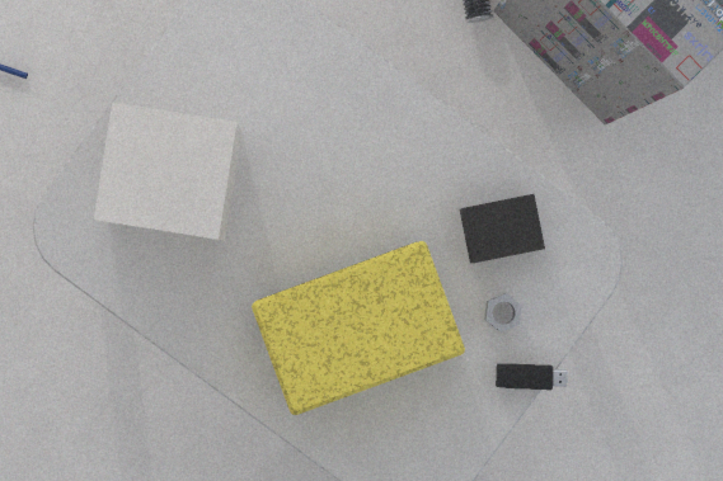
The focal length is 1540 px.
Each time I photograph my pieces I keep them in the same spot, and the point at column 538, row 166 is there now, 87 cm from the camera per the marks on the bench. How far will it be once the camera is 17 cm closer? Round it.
70 cm

